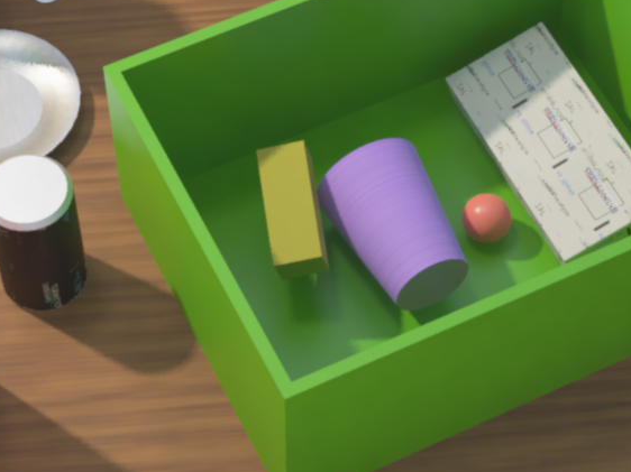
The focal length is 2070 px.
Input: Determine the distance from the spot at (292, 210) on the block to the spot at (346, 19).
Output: ~0.15 meters
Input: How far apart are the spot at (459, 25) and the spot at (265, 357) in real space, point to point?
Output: ~0.4 meters
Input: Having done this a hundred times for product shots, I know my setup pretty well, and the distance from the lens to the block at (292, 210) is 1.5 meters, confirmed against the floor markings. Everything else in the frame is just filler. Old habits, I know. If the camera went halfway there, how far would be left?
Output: 0.75 meters
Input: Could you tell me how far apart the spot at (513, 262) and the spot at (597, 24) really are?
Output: ~0.2 meters
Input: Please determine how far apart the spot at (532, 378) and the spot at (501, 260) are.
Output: ~0.12 meters
